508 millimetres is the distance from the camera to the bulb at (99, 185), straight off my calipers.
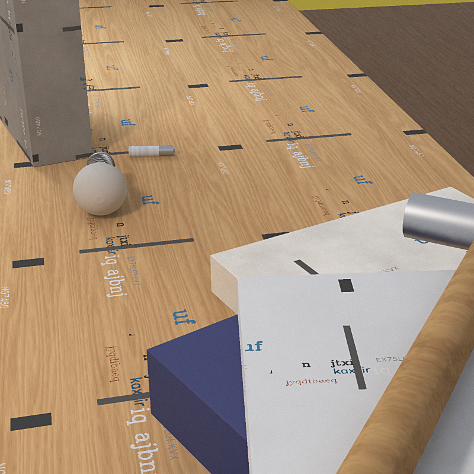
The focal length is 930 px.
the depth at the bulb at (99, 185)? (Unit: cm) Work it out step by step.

Distance from the camera ≈ 50.8 cm (given)
Answer: 50.8 cm
